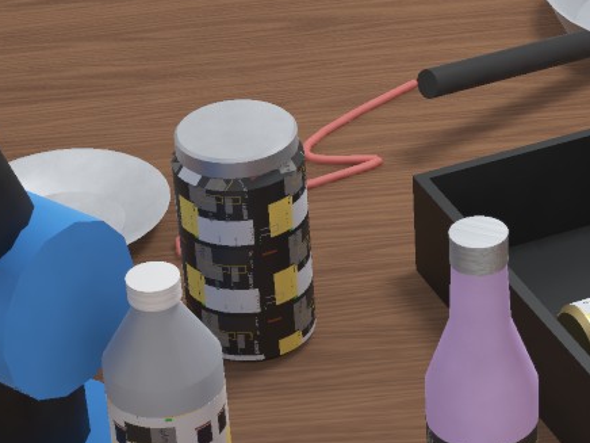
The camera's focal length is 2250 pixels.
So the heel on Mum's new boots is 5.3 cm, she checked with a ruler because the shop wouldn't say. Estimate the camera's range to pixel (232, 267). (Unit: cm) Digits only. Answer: 140.8
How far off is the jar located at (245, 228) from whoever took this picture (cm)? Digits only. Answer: 139.2
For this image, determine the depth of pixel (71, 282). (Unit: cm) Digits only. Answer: 124.7
